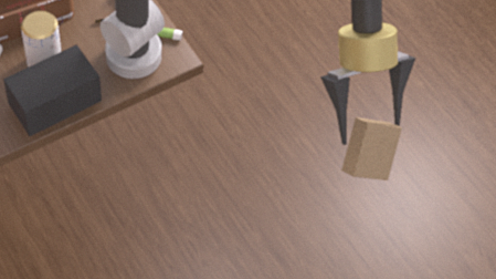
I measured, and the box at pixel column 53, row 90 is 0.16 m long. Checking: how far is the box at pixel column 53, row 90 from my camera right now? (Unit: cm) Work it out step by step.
True size ≈ 16.0 cm (from the question)
Opposite edges: (12, 109), (94, 68)
Size in pixels = sqrt((94 - 12)^2 + (109 - 68)^2) = 92 px
Focal length ≈ 1070 px
Depth = focal length * true size / size in pixels = 1070 * 16.0 / 92 = 186.1 cm
